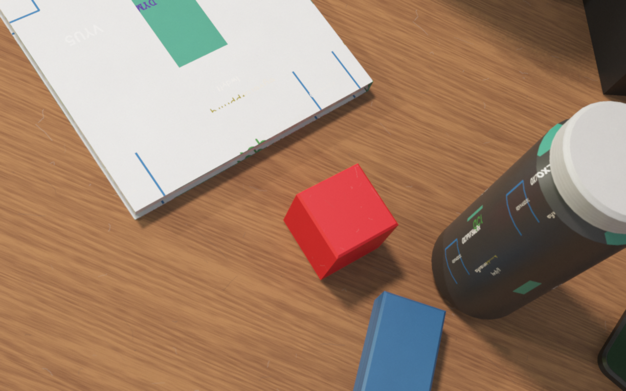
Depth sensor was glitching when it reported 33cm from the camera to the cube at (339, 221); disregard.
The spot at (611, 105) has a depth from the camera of 33cm.
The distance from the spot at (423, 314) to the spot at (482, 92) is 16cm.
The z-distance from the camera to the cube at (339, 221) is 41cm.
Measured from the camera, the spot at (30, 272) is 41cm away.
